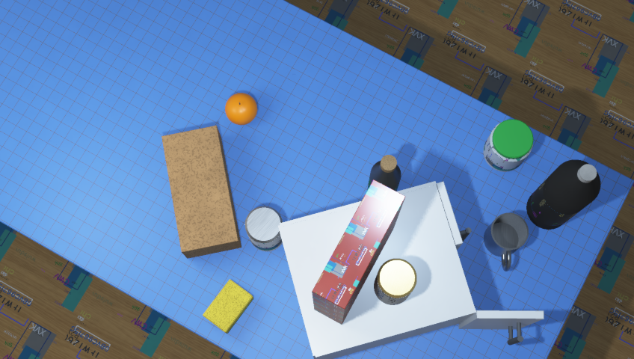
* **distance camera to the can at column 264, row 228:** 1.8 m.
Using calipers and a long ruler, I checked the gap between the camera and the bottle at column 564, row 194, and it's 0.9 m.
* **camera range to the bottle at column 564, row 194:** 0.9 m.
